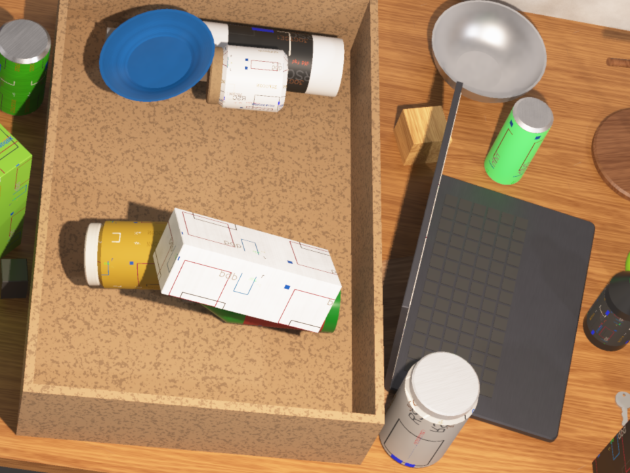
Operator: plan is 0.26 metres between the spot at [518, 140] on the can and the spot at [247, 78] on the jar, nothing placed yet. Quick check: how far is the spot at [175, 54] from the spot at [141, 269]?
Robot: Somewhere around 0.32 metres.
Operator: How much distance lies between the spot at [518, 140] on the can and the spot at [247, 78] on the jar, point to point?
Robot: Estimated: 0.35 metres.
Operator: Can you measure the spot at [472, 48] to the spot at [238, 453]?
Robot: Straight line: 0.69 metres.
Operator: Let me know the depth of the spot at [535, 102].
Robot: Maybe 2.24 metres.
